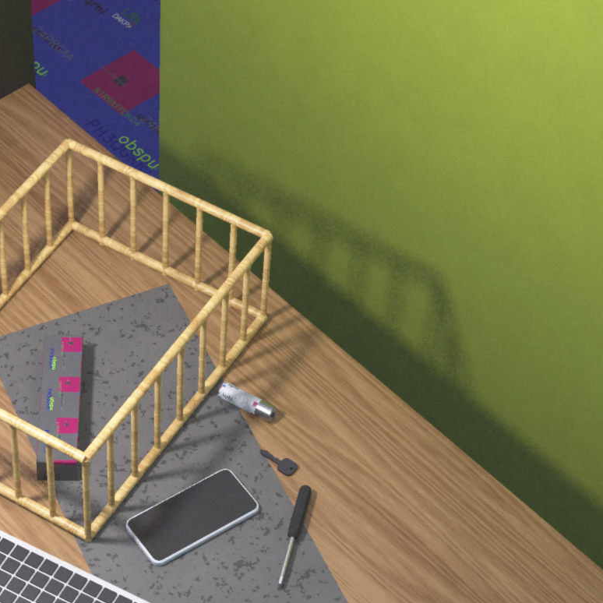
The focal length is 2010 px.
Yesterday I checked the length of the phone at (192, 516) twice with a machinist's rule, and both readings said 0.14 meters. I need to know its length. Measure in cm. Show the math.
Actual size = 14.0 cm (from the question)
Answer: 14.0 cm
